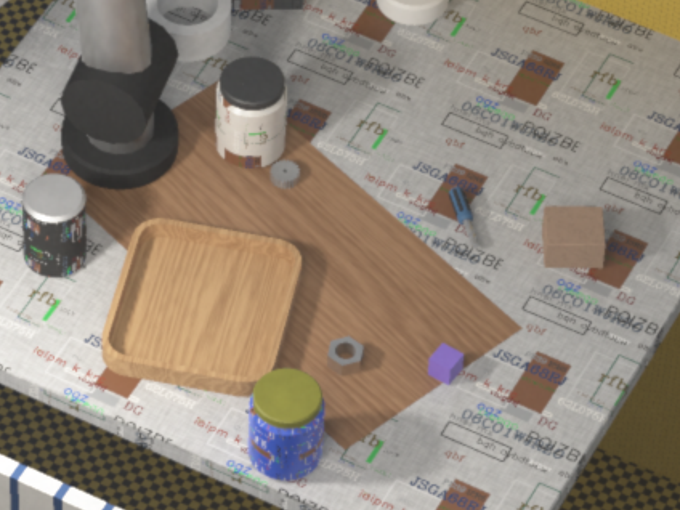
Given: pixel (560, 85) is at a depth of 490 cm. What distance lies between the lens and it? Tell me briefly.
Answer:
Based on your figure, 490 cm.
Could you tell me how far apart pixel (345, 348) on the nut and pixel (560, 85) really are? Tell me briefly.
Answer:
I get 46 cm.
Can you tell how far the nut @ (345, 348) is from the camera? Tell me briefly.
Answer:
464 cm.
